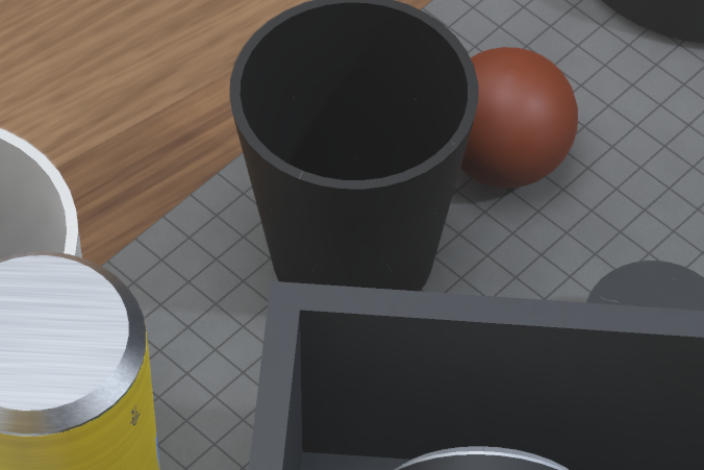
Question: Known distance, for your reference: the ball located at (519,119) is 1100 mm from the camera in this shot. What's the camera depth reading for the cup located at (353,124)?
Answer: Approximately 1109 mm

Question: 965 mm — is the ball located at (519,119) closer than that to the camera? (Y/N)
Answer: N

